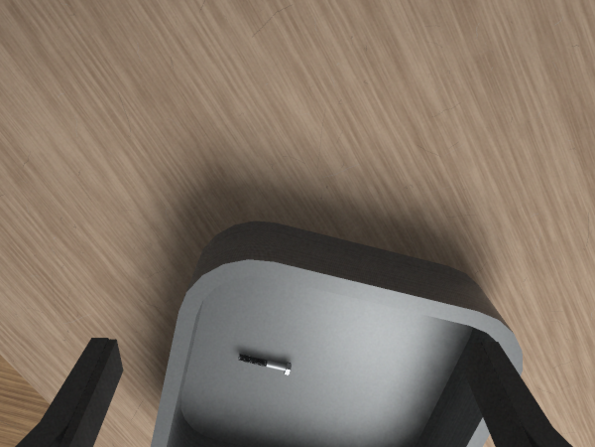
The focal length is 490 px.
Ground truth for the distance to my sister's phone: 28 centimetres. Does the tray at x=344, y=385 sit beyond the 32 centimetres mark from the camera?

no

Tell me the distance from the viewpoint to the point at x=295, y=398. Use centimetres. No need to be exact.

28 centimetres

